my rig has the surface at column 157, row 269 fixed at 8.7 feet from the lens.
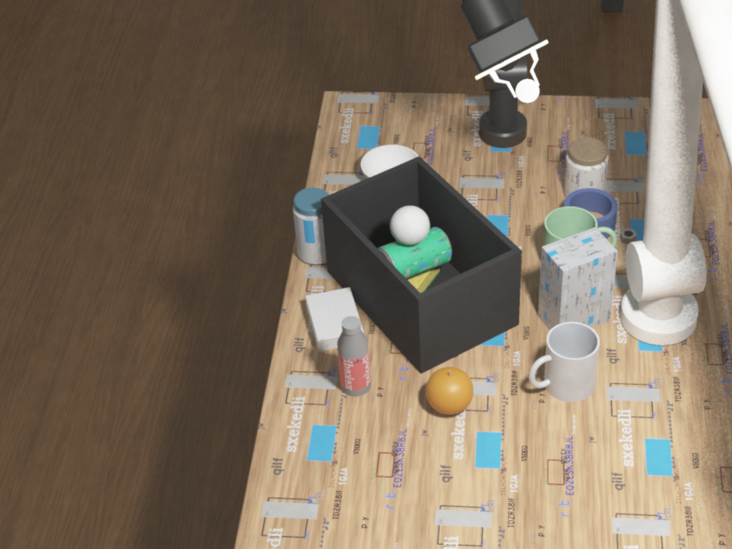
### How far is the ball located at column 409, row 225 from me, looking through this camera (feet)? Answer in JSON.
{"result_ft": 5.9}

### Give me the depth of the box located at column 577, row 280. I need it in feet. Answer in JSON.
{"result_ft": 5.7}

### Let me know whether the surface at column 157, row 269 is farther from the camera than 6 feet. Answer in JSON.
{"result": true}

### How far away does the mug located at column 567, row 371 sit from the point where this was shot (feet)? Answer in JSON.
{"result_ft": 5.5}

